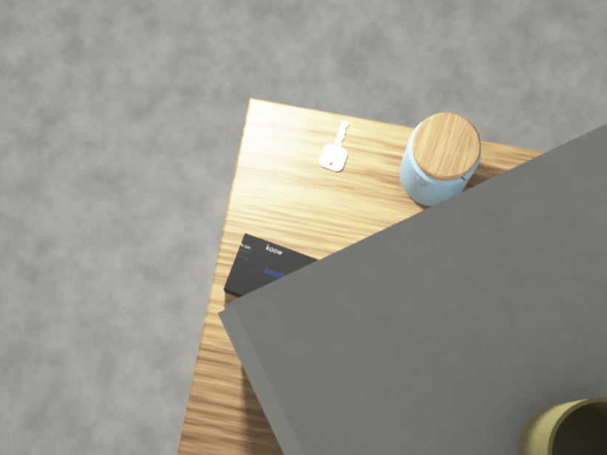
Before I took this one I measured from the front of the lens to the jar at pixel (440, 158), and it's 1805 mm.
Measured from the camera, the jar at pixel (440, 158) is 1805 mm away.
